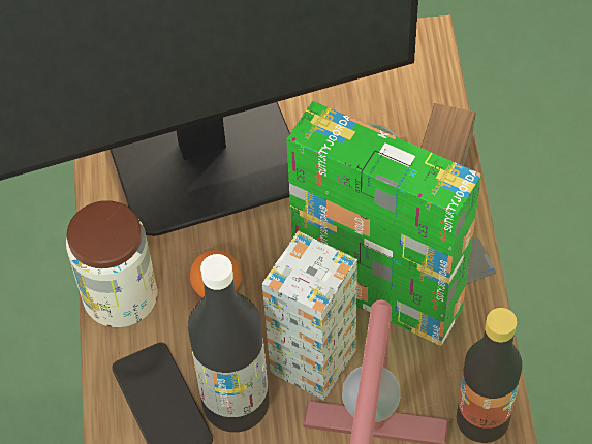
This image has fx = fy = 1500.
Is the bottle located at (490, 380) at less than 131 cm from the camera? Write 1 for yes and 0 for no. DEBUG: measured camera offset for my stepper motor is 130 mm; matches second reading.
0
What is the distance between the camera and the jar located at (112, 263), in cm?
Maybe 164 cm.
